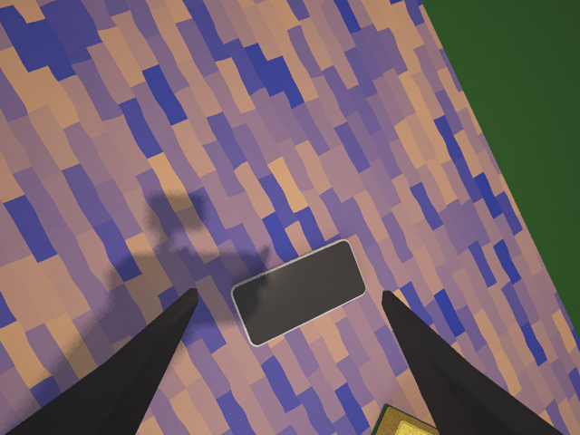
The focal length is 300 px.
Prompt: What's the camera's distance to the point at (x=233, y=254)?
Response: The range from the camera to the point at (x=233, y=254) is 33.8 centimeters.

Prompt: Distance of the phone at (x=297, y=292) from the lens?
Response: Along the camera's viewing axis, the phone at (x=297, y=292) is 34.4 centimeters out.

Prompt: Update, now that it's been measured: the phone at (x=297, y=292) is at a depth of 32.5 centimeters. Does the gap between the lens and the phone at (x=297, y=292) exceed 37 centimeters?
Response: no

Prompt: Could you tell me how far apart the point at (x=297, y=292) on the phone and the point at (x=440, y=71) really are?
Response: The direct distance between the point at (x=297, y=292) on the phone and the point at (x=440, y=71) works out to 33.7 centimeters.

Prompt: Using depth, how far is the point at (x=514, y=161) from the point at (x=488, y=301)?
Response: Measured in 3D, the distance from the point at (x=514, y=161) to the point at (x=488, y=301) is 136.6 centimeters.

